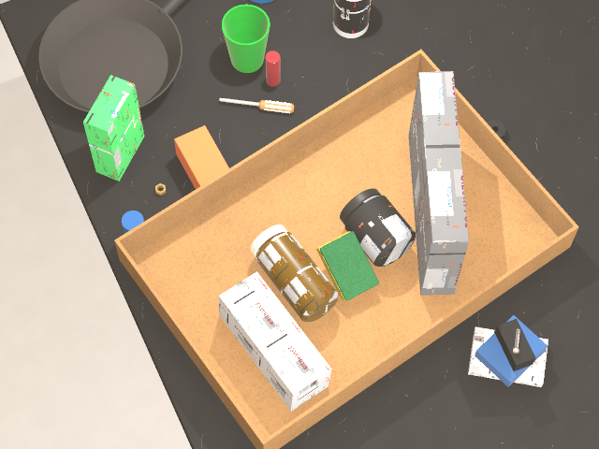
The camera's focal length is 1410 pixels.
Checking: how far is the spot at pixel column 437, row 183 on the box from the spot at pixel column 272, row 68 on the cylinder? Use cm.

41

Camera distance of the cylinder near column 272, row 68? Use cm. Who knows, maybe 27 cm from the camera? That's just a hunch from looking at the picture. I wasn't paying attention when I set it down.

233

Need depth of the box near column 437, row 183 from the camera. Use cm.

207

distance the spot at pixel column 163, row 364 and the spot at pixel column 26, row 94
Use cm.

115

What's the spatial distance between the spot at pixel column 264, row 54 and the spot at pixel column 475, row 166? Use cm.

40

